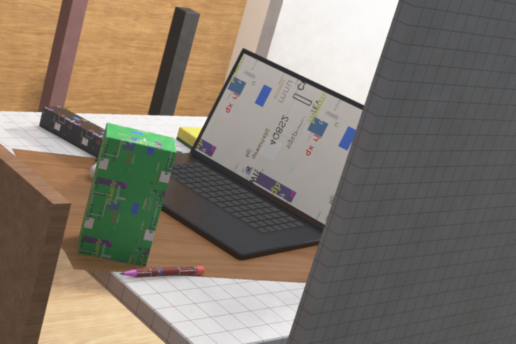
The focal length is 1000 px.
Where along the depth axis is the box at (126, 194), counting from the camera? About 1.34 m.
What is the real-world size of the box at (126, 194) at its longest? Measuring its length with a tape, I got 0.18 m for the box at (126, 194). 0.18 m.
